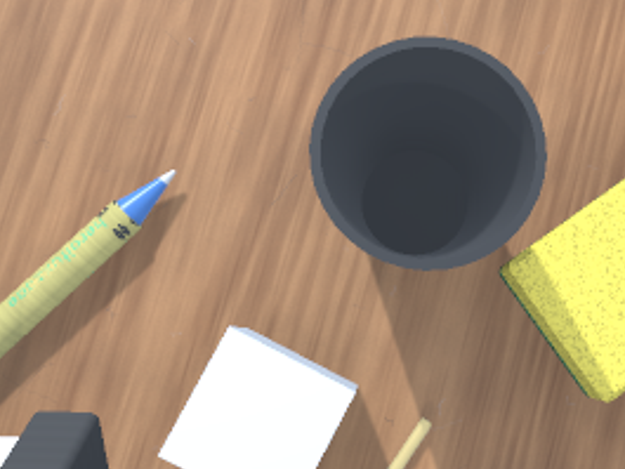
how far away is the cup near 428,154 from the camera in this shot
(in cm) 37.3
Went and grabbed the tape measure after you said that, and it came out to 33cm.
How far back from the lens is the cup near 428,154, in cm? 33
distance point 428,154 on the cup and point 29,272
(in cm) 13.6
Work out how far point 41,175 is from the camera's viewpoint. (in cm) 34.1
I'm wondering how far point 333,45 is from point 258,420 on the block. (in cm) 13.1
